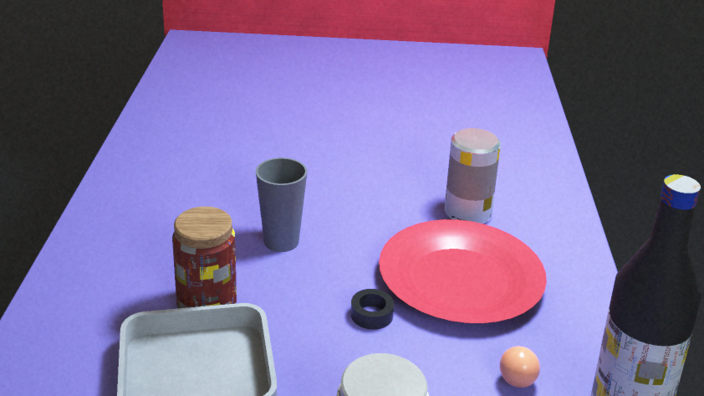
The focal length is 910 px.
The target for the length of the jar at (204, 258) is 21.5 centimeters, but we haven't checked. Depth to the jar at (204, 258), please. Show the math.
Physical size ≈ 11.3 cm
Endpoints: (201, 207), (208, 304)
Apparent size = √((208 - 201)² + (304 - 207)²) = 97 px
Depth = focal length × physical size / apparent size = 910 × 11.3 / 97 = 106.0 cm
